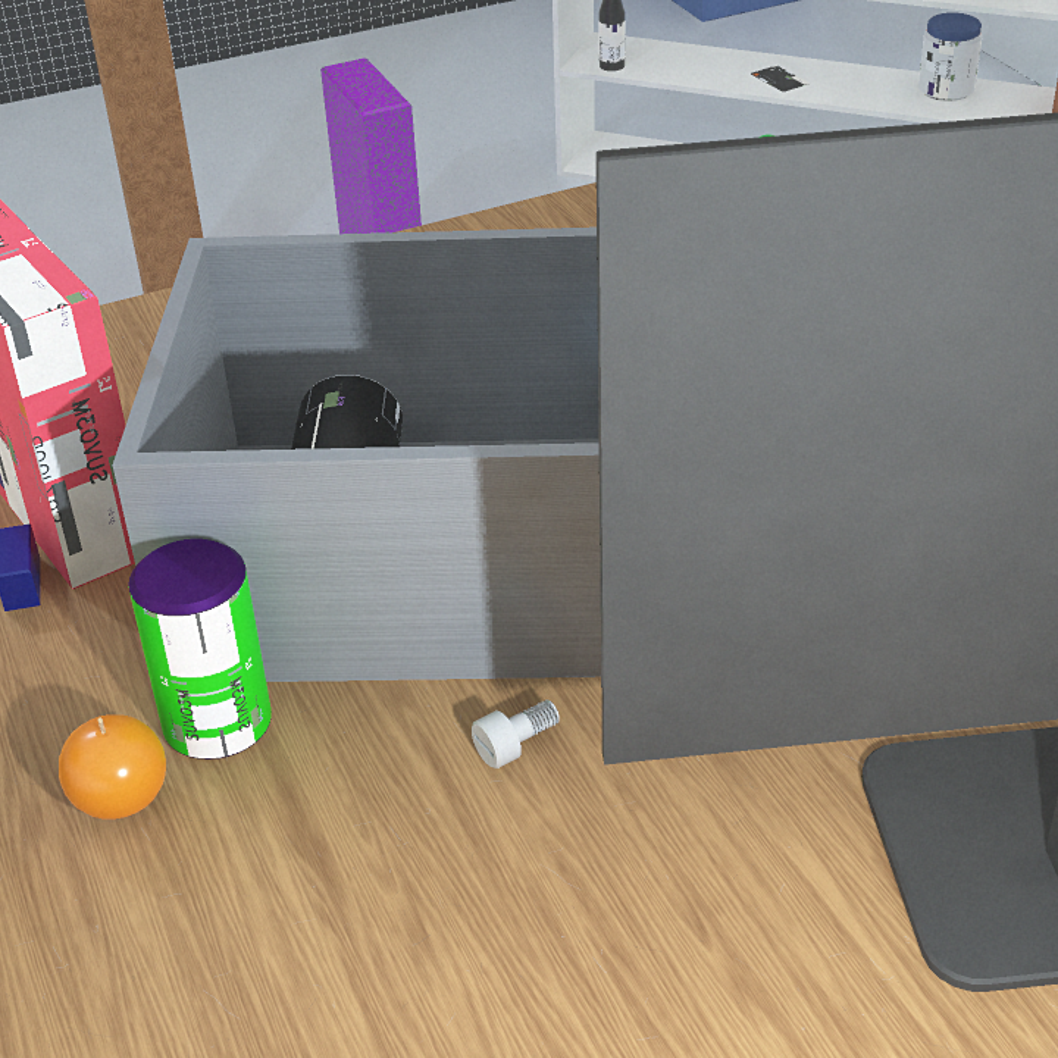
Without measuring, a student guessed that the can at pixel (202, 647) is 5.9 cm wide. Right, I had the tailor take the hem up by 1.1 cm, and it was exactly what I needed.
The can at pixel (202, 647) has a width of 6.3 cm.
